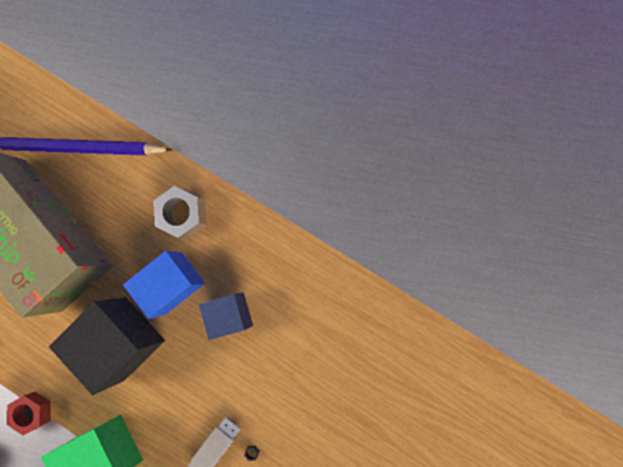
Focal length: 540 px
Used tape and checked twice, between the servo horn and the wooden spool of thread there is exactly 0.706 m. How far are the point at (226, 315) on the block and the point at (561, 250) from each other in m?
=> About 0.238 m
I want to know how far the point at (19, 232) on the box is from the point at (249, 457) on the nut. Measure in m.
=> About 0.222 m
